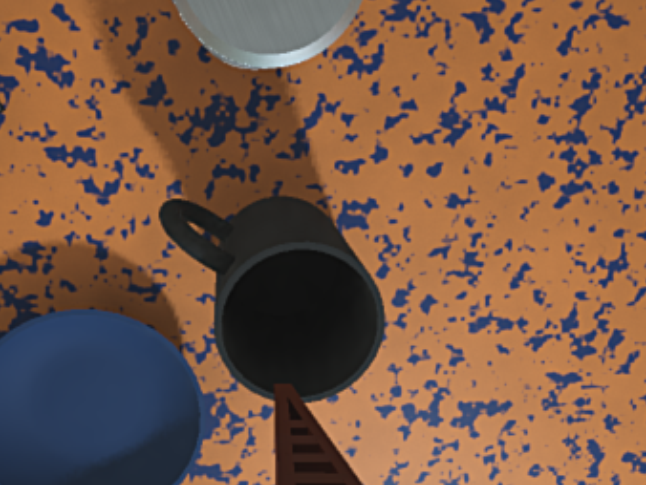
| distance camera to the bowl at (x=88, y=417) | 35 cm |
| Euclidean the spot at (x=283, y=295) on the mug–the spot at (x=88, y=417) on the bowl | 13 cm |
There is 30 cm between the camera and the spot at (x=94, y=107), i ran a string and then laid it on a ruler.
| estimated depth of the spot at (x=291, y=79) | 31 cm |
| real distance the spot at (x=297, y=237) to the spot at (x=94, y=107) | 13 cm |
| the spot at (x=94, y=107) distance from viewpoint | 30 cm |
